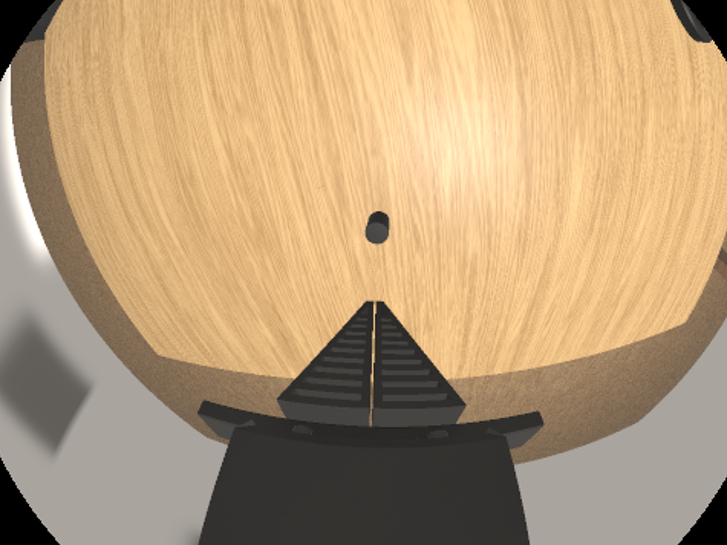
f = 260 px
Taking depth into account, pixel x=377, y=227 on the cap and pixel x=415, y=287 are 8cm apart.
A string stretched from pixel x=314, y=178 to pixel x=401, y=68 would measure 11cm.
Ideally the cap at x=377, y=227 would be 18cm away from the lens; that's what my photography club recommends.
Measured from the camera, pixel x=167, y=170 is 20cm away.
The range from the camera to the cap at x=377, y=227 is 19cm.
